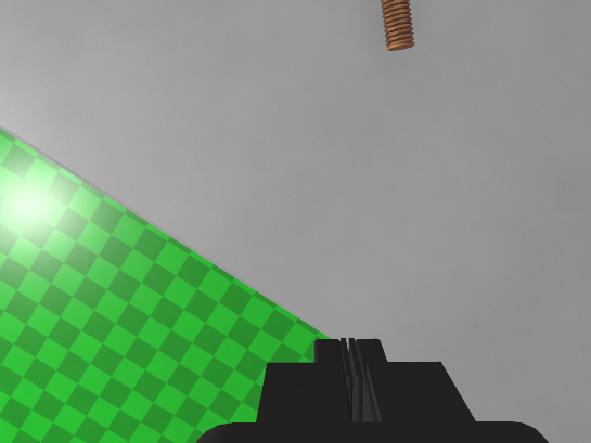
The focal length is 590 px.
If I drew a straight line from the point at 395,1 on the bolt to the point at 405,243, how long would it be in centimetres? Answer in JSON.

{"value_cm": 10.1}

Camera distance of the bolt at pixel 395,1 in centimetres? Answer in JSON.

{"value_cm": 23.2}

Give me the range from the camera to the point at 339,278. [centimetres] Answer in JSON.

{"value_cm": 26.1}

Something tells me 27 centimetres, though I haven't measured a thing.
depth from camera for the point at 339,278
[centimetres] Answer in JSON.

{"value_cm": 26.1}

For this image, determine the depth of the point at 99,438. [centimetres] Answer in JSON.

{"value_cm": 99.7}

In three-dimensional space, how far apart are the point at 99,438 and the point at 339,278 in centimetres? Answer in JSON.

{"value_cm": 88.1}

